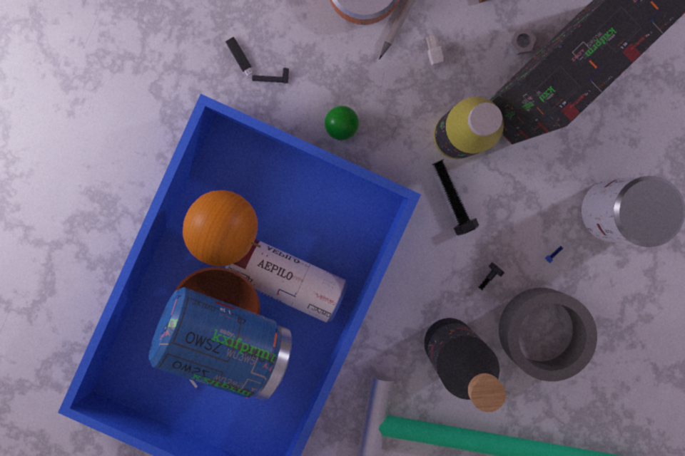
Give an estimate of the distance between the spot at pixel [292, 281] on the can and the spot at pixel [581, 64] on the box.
About 37.2 centimetres.
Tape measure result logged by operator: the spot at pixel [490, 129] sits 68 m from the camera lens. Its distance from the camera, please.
Roughly 67.6 centimetres. The 68 m figure must have the wrong number or unit.
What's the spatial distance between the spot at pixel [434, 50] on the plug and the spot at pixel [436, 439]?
About 45.1 centimetres.
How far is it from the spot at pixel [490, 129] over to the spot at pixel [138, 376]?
About 50 centimetres.
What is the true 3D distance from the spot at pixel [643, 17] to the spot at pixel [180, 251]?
About 54.8 centimetres.
